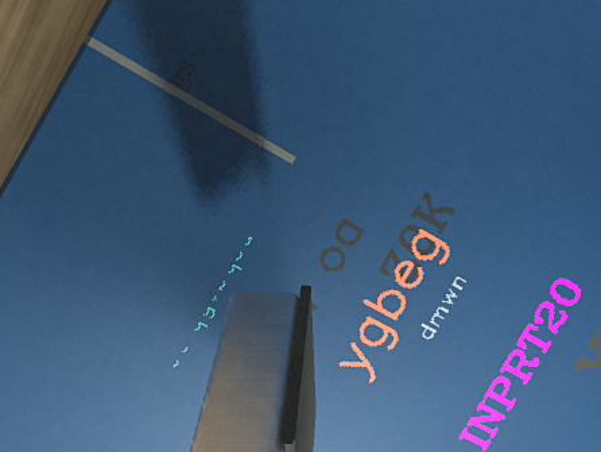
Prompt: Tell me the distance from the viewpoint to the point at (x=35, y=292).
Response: about 5.1in

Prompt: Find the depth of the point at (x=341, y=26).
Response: about 5.1in

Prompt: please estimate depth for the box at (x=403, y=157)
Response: about 5.4in

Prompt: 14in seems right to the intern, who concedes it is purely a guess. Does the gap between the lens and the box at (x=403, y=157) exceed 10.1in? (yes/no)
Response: no

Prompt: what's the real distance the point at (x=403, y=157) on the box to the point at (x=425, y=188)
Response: about 0.3in

